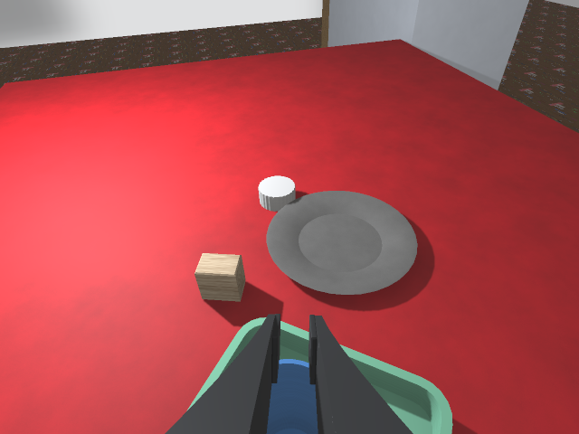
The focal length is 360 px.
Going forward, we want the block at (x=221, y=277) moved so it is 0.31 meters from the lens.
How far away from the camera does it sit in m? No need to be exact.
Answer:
Approximately 0.36 meters
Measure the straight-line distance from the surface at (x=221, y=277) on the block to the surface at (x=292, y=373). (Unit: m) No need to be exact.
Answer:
Approximately 0.14 meters
